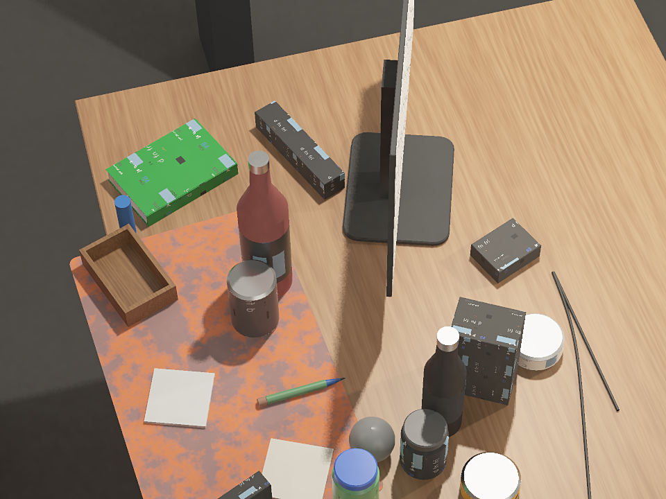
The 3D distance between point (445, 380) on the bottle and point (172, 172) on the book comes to 2.1ft.
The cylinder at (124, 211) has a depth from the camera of 8.4ft.
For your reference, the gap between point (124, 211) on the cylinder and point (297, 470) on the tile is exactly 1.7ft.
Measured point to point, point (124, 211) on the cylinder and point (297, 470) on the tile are 1.7ft apart.
